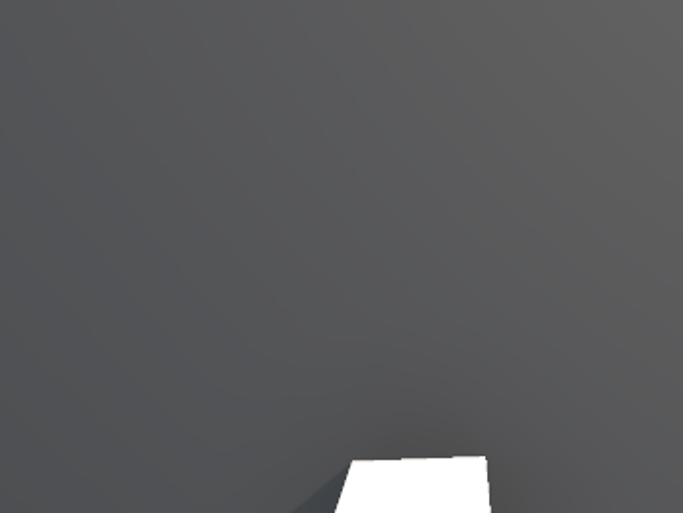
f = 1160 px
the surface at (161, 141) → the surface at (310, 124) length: 3.5 cm
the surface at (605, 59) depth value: 24.9 cm
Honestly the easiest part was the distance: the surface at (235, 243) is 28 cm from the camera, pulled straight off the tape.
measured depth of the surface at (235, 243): 28 cm
